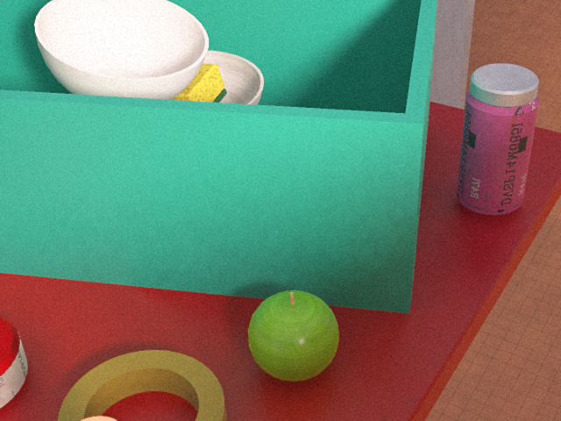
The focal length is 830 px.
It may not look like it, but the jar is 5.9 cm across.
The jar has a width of 5.9 cm.
